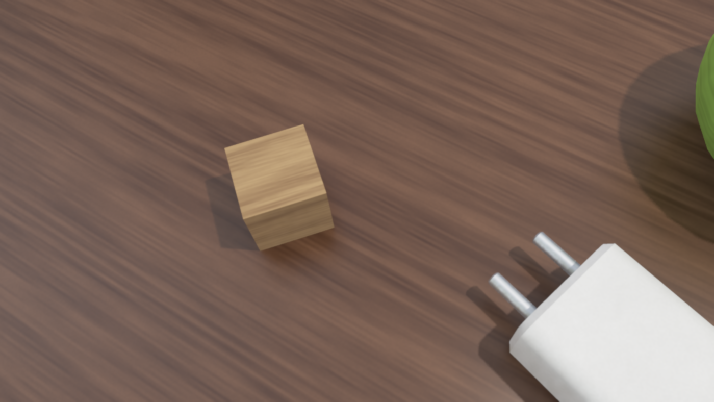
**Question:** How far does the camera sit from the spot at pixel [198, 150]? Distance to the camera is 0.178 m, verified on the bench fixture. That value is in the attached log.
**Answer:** It's 0.178 m.

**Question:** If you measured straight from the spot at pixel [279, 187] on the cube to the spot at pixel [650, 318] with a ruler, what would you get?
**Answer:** I get 0.084 m.

